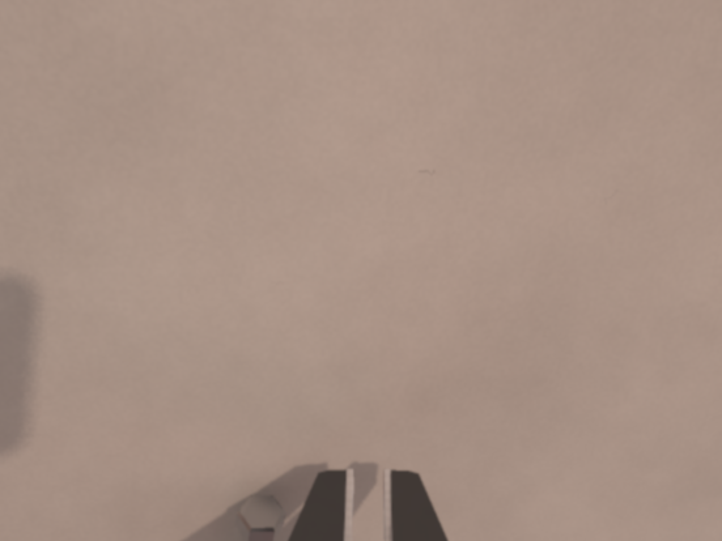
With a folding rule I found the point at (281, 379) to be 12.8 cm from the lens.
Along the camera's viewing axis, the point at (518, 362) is 13.7 cm out.
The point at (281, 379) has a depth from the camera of 12.8 cm.
